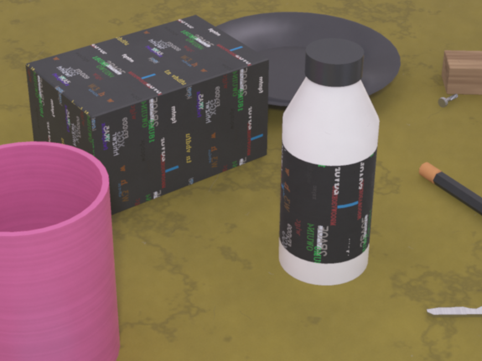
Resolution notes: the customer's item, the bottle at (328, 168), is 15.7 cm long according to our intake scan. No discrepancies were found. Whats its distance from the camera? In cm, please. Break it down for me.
Physical size = 15.7 cm, as given
Endpoints: (323, 285), (334, 38)
Apparent size = sqrt((334 - 323)^2 + (285 - 38)^2) = 247 px
Focal length ≈ 1100 px
Distance from the camera = focal length * physical size / apparent size = 1100 * 15.7 / 247 = 69.9 cm
